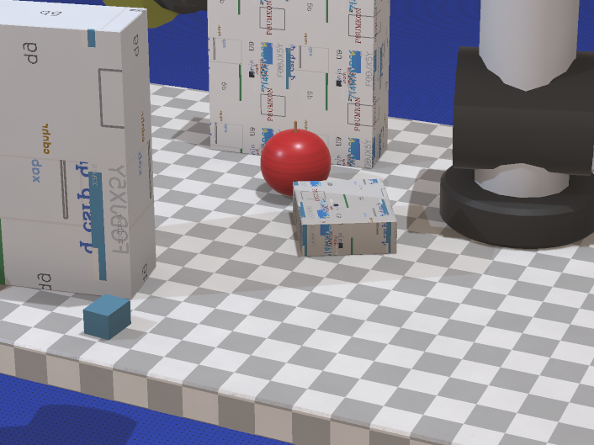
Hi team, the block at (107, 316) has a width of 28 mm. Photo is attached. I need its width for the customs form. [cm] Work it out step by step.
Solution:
Physical size = 2.8 cm (from the question)
Answer: 2.8 cm
